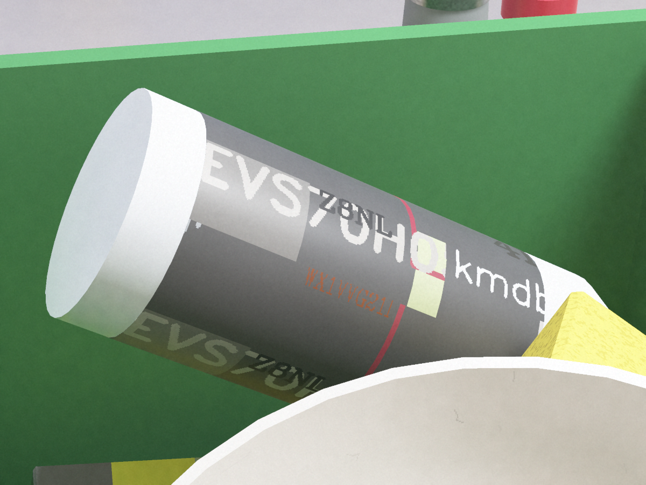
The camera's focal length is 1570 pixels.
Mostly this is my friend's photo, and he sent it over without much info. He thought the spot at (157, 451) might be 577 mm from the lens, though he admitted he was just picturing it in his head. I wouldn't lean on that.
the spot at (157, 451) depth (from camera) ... 559 mm.
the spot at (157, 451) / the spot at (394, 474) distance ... 219 mm.
